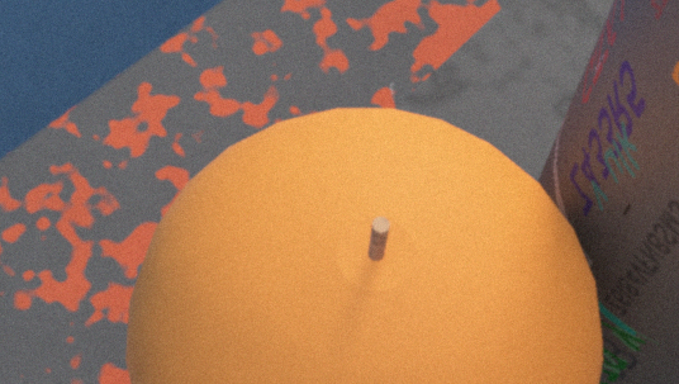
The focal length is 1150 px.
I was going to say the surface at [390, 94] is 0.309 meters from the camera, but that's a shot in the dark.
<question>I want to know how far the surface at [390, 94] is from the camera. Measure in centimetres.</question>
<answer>About 27.7 cm</answer>
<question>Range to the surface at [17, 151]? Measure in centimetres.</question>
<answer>About 26.6 cm</answer>
